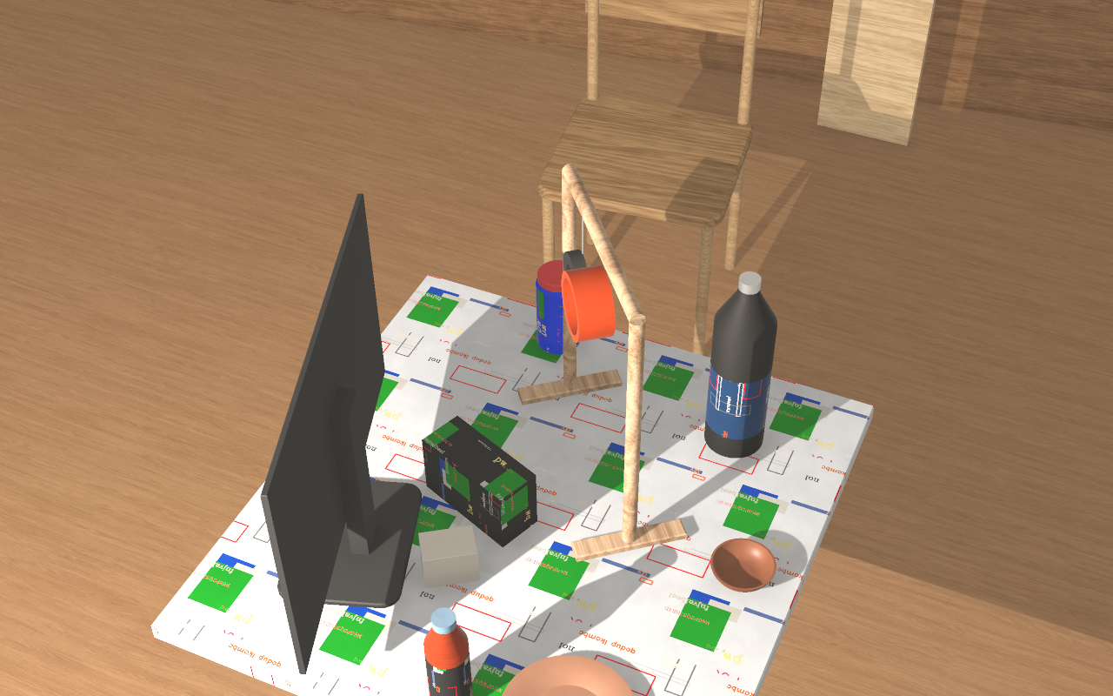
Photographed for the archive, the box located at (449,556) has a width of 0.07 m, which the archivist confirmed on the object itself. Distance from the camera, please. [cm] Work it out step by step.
True size = 7.0 cm (your figure)
Endpoints: (422, 560), (477, 552)
Apparent size = √((477 - 422)² + (560 - 552)²) = 56 px
Focal length ≈ 1480 px
Distance = focal length × true size / apparent size = 1480 × 7.0 / 56 = 185.0 cm
